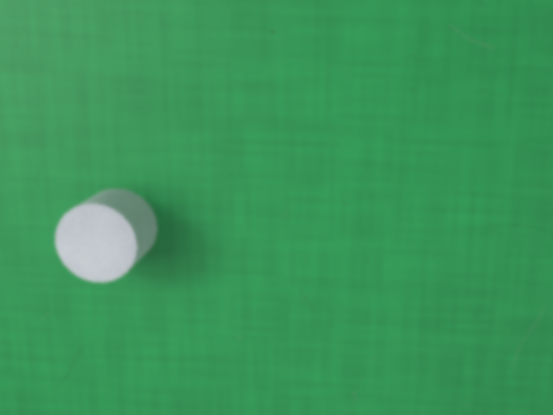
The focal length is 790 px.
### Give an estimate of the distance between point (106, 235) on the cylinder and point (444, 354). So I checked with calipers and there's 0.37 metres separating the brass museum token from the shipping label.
roughly 0.125 metres

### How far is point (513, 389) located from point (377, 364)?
roughly 0.051 metres

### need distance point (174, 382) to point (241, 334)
roughly 0.032 metres

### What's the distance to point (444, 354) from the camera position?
roughly 0.279 metres

